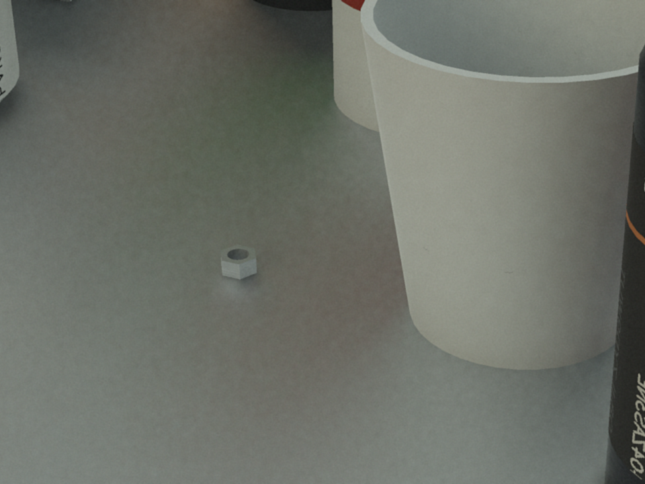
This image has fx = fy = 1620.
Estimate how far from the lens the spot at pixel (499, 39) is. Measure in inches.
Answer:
17 in.
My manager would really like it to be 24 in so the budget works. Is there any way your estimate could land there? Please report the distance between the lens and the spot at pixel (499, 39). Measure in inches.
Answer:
Its depth is about 17 in.
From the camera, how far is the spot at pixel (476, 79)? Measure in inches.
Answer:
Somewhere near 14.1 in.
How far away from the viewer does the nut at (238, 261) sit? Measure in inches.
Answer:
Looks like 17.6 in.
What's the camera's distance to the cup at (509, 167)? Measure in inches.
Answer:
14.6 in.
